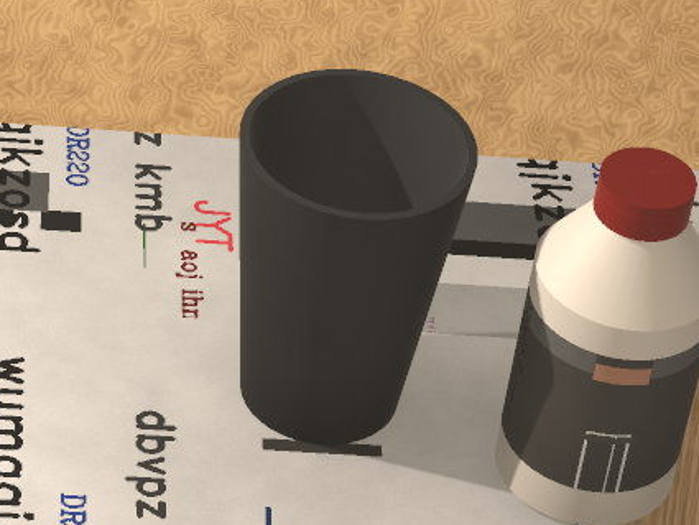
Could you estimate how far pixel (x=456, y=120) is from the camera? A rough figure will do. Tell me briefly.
Estimated at 47 inches.

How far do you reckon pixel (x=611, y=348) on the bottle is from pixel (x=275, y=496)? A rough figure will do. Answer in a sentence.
I get 5 inches.

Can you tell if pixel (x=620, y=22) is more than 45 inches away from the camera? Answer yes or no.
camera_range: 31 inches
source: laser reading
No.

